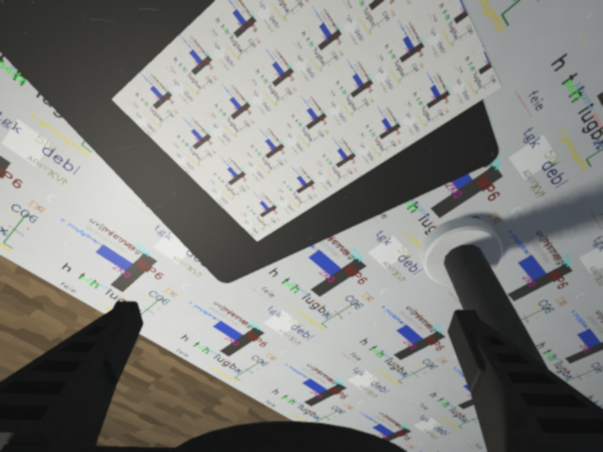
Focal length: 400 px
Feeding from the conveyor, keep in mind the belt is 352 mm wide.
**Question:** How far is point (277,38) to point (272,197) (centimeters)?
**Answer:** Approx. 16.1 centimetres.

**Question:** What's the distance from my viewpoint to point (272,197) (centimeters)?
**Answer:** Approx. 43.8 centimetres.

